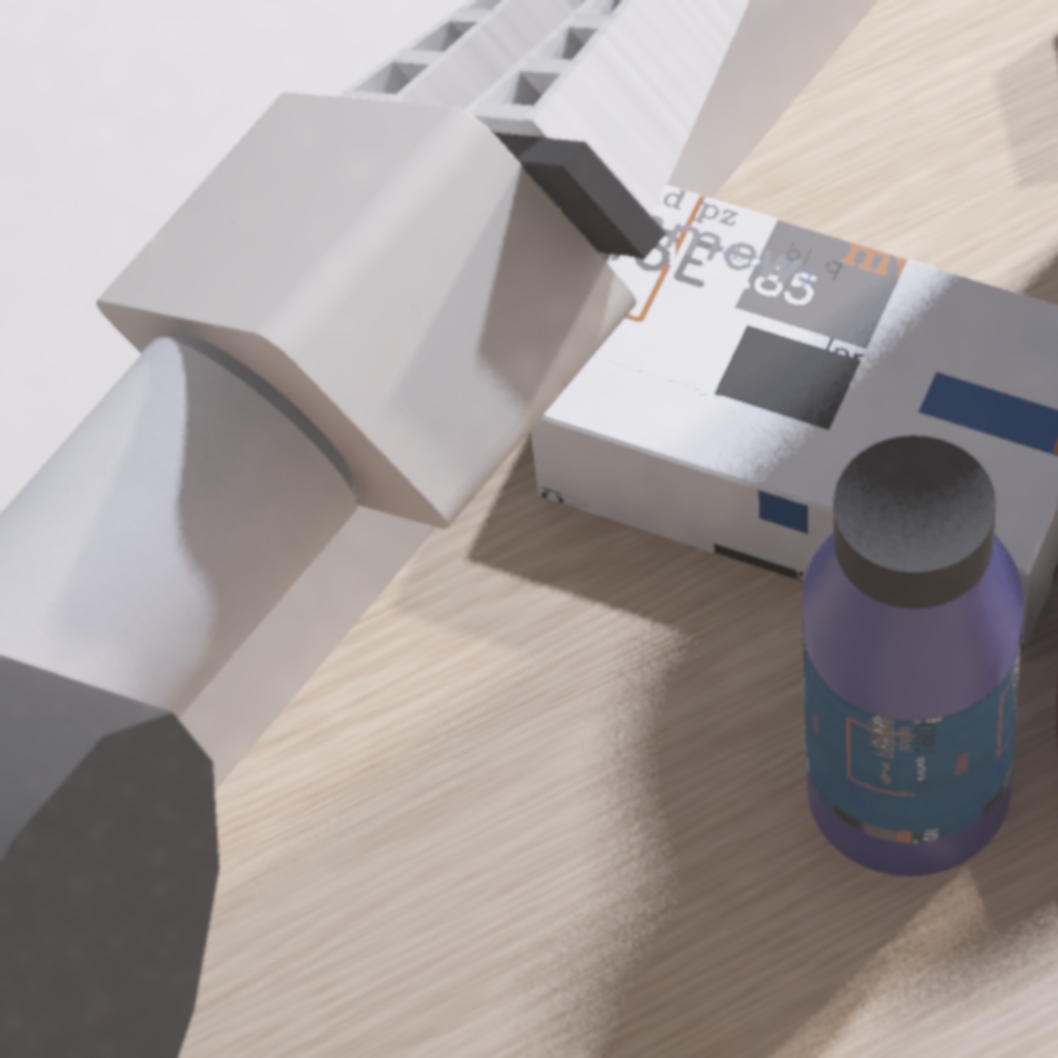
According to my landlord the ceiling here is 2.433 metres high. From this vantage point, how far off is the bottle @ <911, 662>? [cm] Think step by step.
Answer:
Real span: about 4.1 cm
Opposite edges: (804, 655), (1019, 655)
Apparent span = 1019 - 804 = 215 px
Focal length: about 4070 px
Distance from the camera = focal length * real span / apparent span = 4070 * 4.1 / 215 = 77.6 cm
